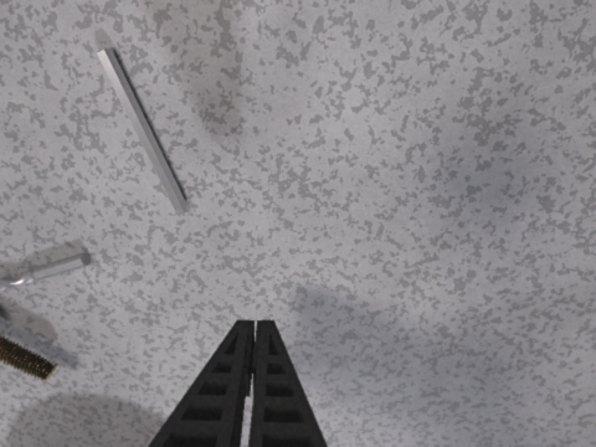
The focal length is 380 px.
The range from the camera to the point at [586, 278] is 19 cm.
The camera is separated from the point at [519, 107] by 16 cm.
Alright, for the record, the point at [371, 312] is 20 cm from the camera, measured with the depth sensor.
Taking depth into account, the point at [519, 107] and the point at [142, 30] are 15 cm apart.
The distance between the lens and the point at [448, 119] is 16 cm.
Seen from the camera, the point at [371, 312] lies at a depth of 20 cm.
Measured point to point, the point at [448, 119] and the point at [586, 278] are 11 cm apart.
